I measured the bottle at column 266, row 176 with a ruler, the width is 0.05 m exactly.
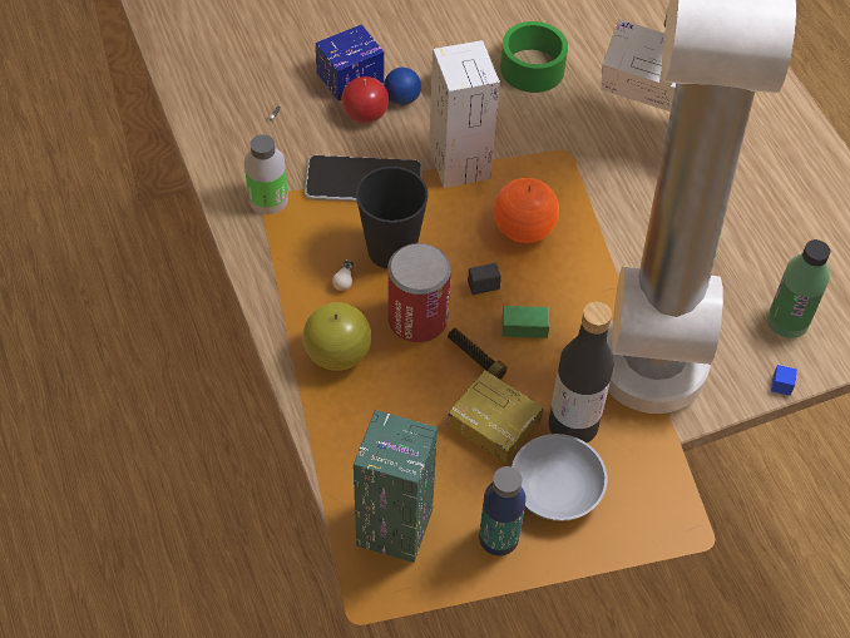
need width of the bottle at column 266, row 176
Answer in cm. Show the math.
Real size = 5.0 cm (as stated)
No estimate is needed, so the answer is 5.0 cm.
